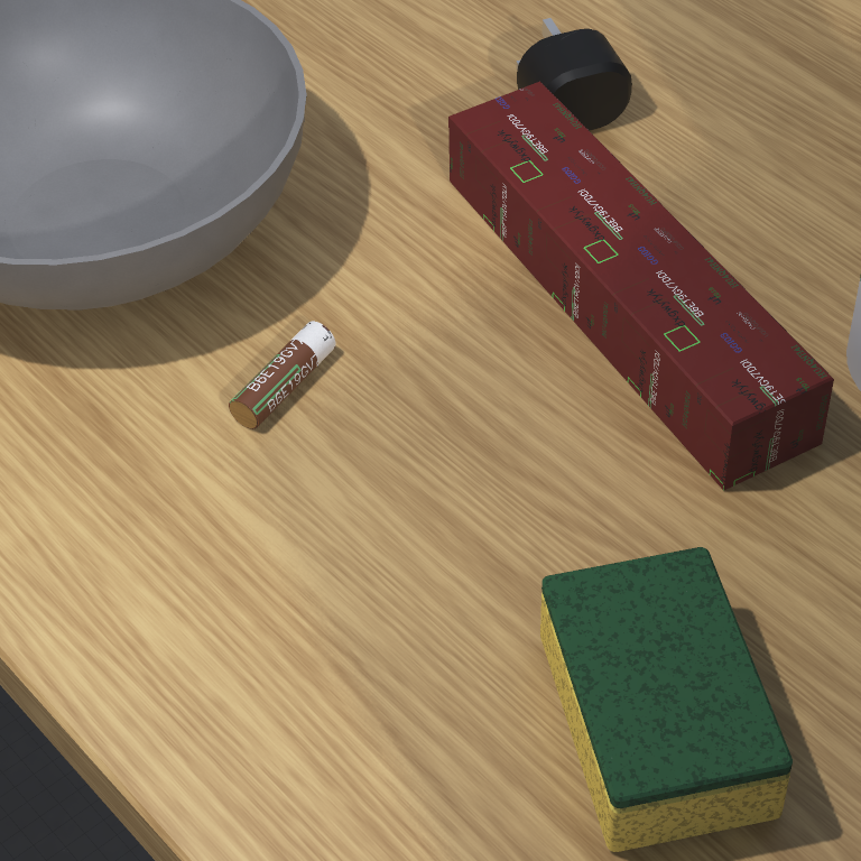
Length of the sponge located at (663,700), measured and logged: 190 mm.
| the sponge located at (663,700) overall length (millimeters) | 190 |
